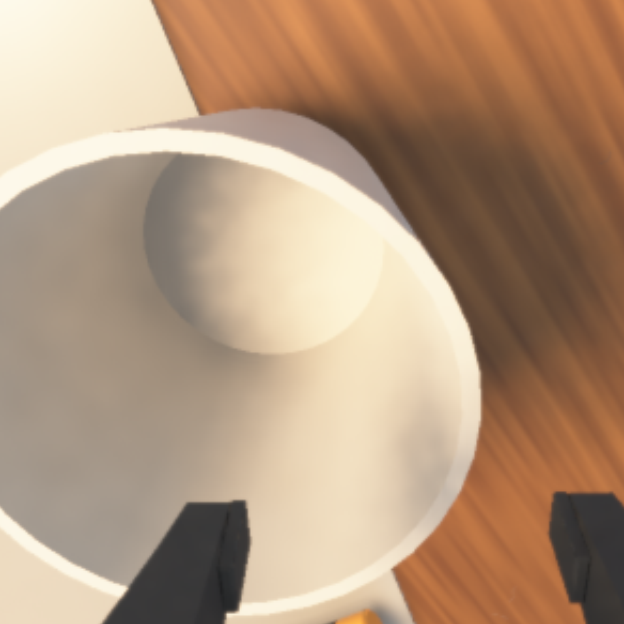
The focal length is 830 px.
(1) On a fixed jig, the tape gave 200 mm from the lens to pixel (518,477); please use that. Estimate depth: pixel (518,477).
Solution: It's 200 mm.
